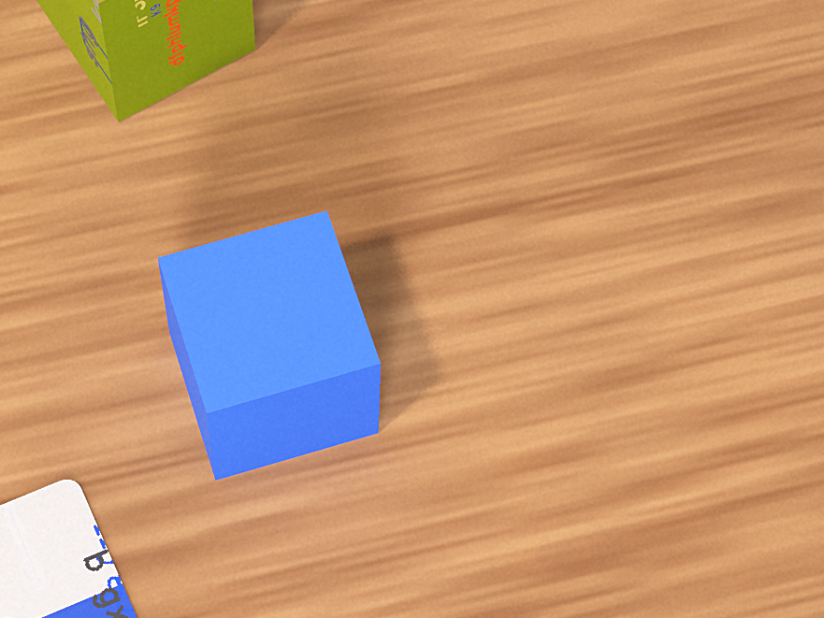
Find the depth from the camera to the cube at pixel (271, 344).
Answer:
0.47 m
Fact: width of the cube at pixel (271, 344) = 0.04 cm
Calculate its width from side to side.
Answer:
Roughly 0.04 m. The 0.04 cm figure must have the wrong number or unit.
